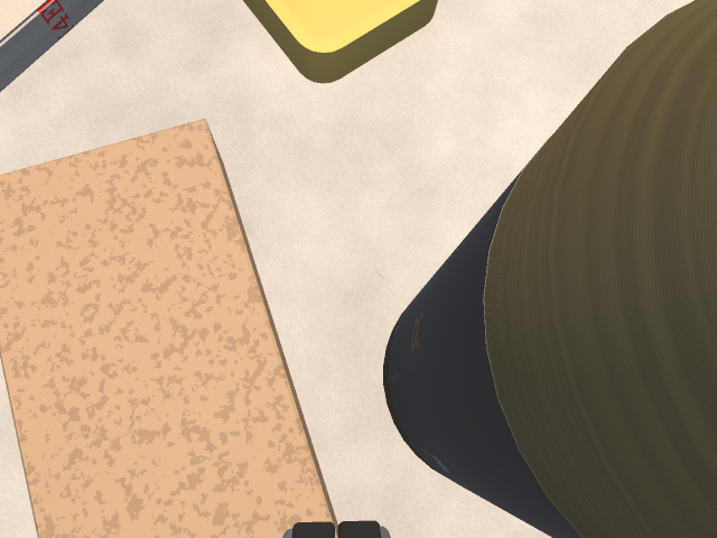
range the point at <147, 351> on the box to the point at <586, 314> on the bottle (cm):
12.6
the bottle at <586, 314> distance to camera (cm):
4.6
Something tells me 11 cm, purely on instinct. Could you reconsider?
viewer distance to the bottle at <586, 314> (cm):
4.6
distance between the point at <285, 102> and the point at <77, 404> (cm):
12
